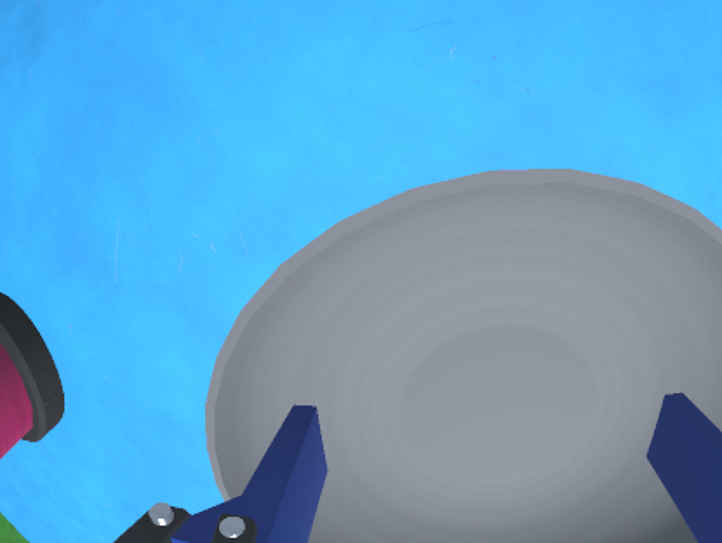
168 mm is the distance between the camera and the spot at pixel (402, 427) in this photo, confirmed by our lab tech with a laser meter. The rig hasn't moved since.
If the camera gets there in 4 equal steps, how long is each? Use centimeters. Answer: 4.2cm
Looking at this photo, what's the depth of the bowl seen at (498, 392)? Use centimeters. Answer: Approximately 15.6cm
